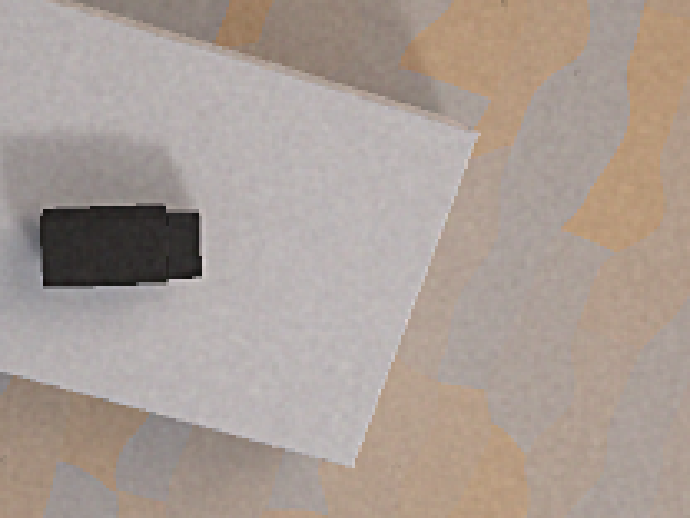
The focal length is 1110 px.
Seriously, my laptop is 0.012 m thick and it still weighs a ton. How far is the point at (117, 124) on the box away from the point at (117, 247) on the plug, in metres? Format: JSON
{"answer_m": 0.041}
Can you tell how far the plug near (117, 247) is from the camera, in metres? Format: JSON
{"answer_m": 0.342}
